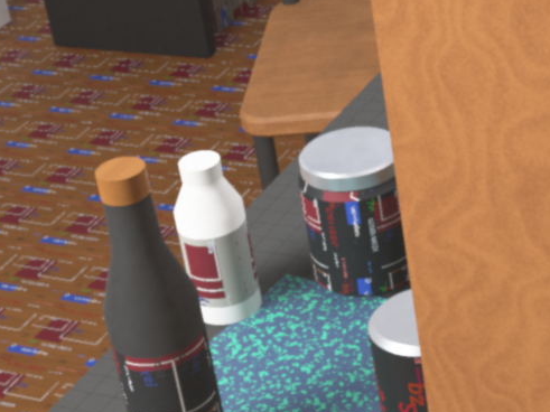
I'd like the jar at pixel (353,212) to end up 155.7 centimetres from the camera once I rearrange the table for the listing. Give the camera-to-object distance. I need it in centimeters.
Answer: 121.4 centimetres
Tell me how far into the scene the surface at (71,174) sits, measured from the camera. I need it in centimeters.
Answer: 319.9 centimetres
